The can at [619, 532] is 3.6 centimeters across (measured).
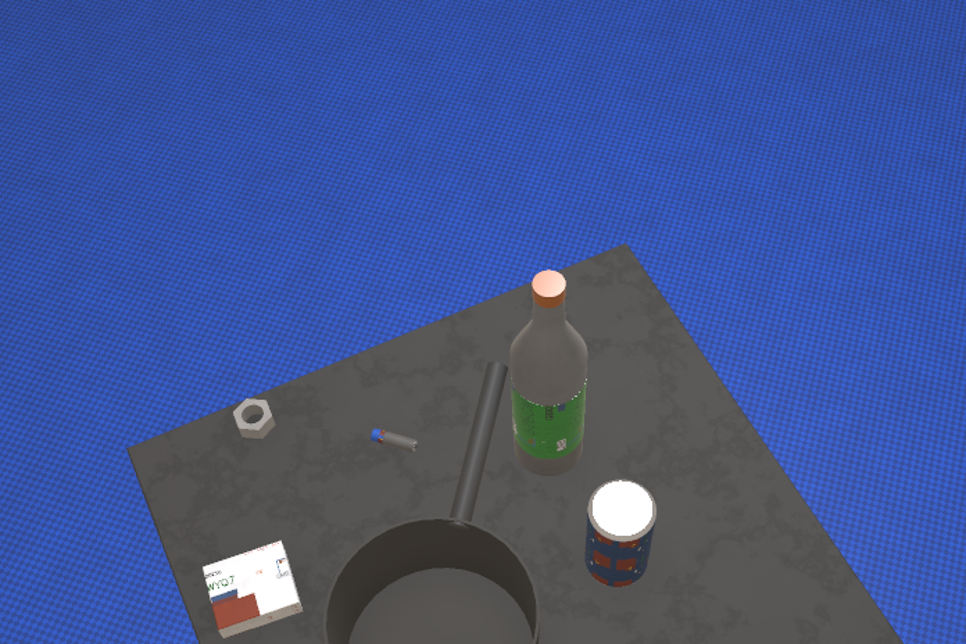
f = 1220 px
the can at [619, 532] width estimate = 3.6 centimeters.
